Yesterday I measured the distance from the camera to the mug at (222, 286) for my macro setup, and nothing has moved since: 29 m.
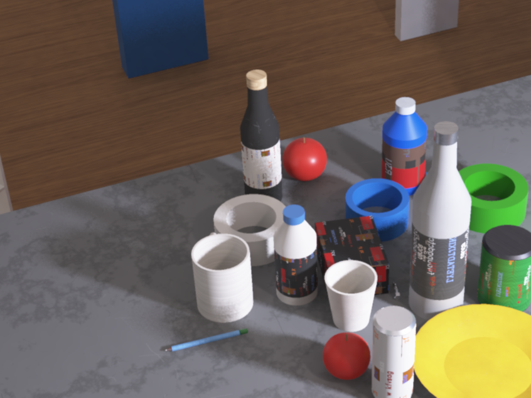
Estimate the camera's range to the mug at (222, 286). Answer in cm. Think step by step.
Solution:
29 m can't be right, so I'll go by the picture.
Physical span ~ 7.9 cm
Edges: (194, 279), (251, 275)
Apparent span = sqrt((251 - 194)**2 + (279 - 275)**2) = 57 px
Focal length ~ 1140 px
Distance = focal length * physical span / apparent span = 1140 * 7.9 / 57 = 158.0 cm
